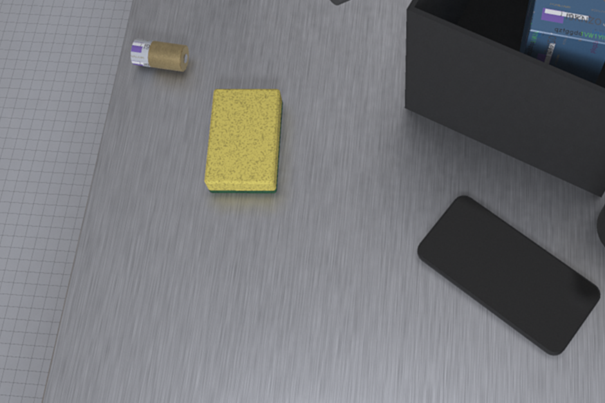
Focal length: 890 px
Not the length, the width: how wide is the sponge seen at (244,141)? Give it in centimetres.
About 6.5 cm.

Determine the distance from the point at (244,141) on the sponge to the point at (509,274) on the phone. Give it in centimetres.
About 26.6 cm.

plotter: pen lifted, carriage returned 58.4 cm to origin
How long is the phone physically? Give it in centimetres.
About 15.1 cm.

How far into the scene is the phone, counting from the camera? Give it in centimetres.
About 76.7 cm.

